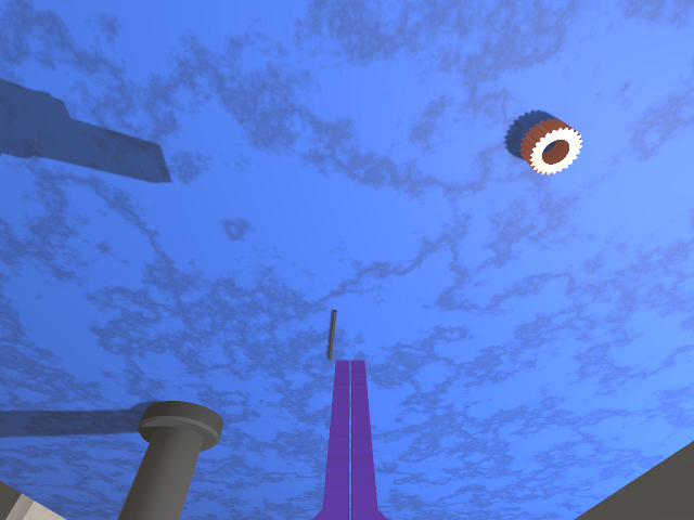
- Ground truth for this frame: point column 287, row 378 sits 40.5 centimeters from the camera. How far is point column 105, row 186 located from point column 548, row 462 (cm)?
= 69.7
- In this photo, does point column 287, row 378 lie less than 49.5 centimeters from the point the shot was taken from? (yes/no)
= Yes
